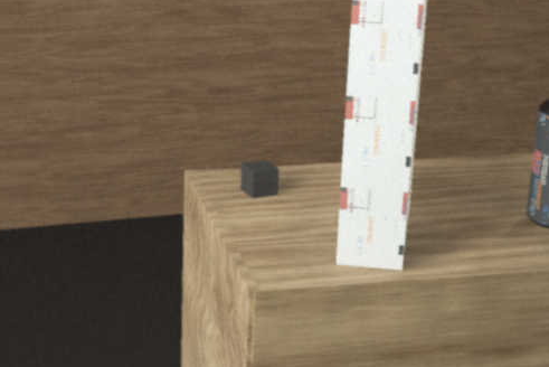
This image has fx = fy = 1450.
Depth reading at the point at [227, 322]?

4.6 ft

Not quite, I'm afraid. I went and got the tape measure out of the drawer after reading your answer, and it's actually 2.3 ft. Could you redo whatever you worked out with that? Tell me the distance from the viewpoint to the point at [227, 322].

2.3 ft

